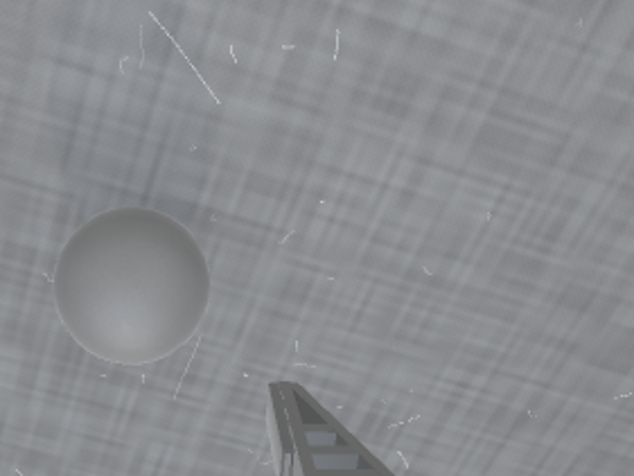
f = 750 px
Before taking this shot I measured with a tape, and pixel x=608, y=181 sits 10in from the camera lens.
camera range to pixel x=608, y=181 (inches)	10
